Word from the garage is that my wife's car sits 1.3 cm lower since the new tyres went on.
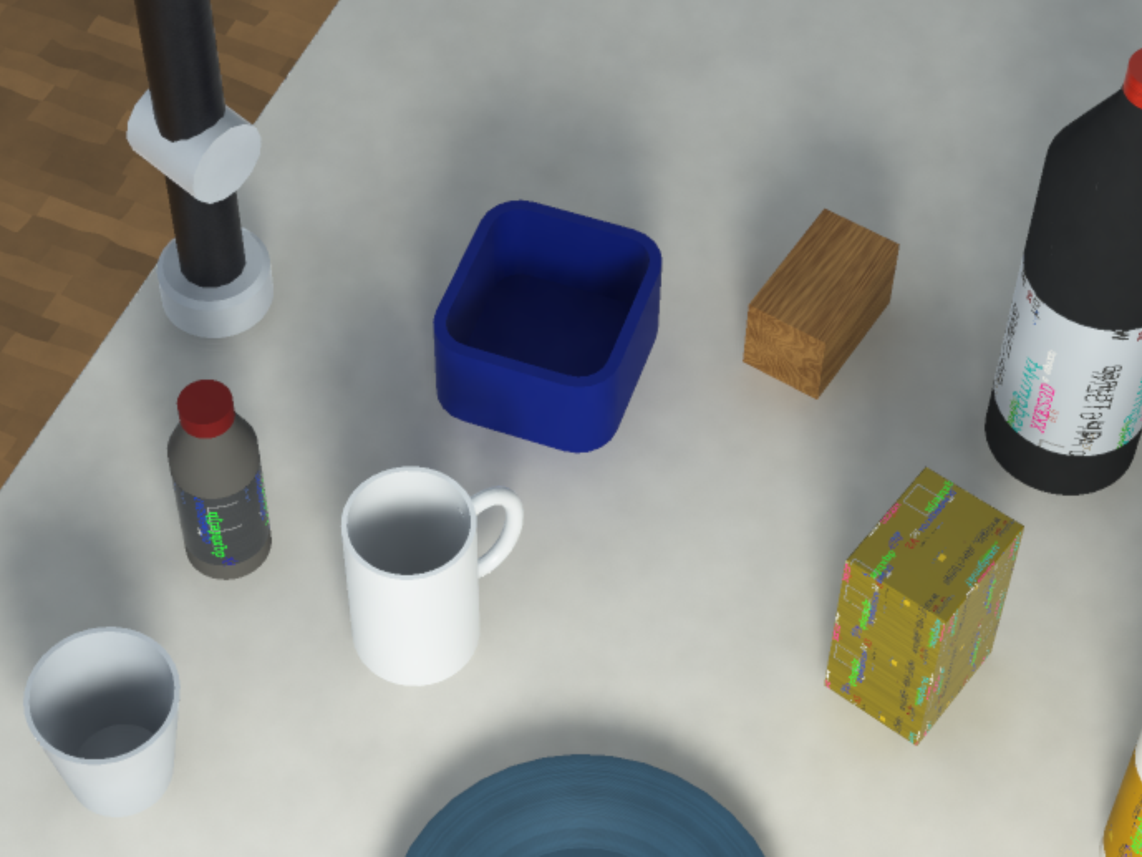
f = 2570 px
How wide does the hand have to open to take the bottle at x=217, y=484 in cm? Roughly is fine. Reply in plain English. Around 5 cm, I'd say.
